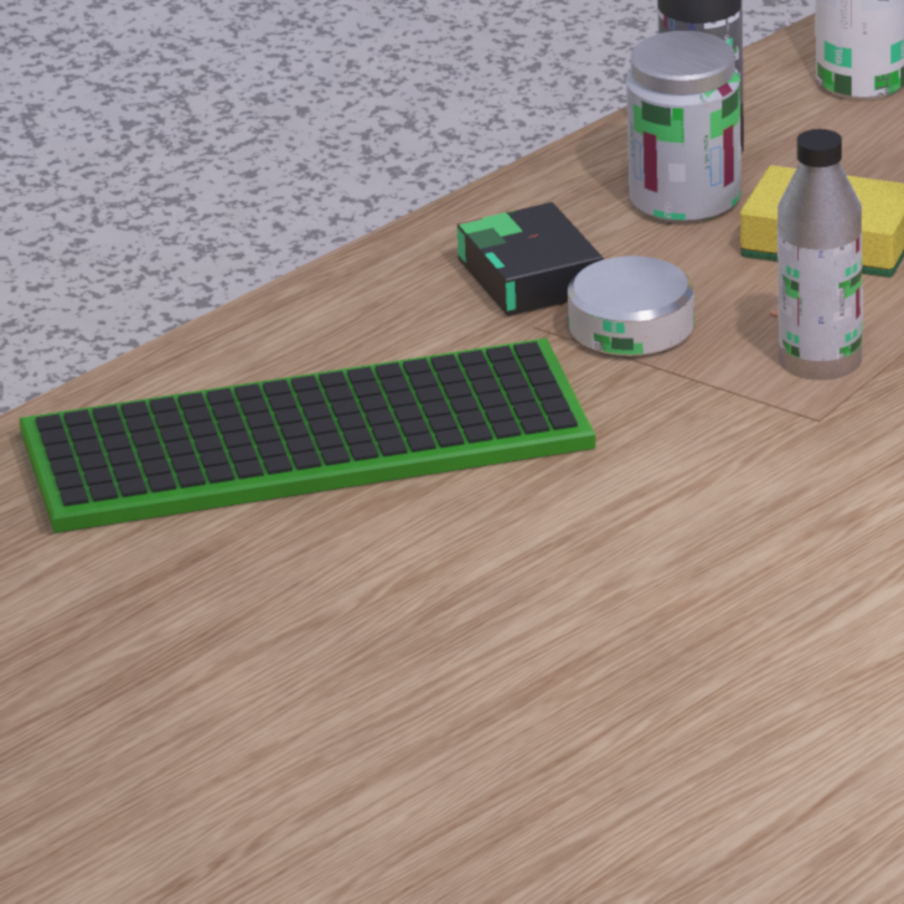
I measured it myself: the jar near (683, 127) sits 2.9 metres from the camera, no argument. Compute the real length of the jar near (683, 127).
The longest visible dimension of the jar near (683, 127) is 0.1 metres.

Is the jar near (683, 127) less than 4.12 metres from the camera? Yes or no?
yes

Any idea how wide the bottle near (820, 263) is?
Edge to edge, the bottle near (820, 263) spans 0.04 metres.

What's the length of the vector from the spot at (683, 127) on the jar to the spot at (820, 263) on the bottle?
A straight line from the spot at (683, 127) on the jar to the spot at (820, 263) on the bottle would be 0.17 metres long.

